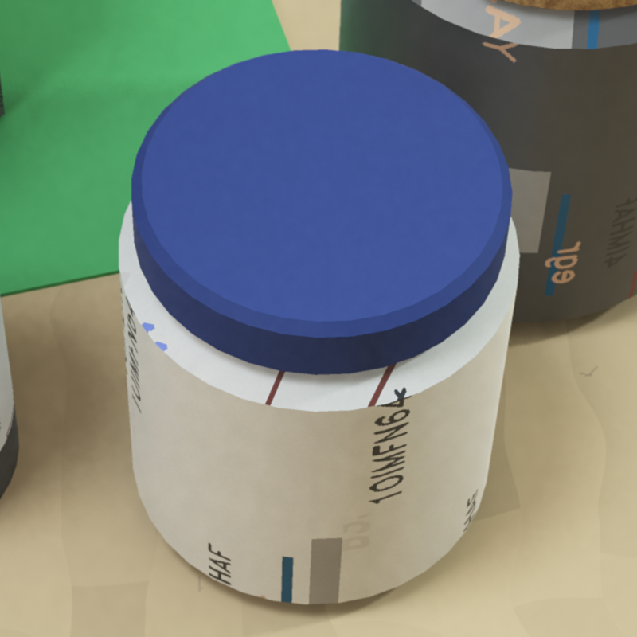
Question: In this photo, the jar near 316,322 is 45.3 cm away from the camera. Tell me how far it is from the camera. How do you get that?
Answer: Distance from the camera ≈ 45.3 cm (as stated)
Answer: 45.3 cm
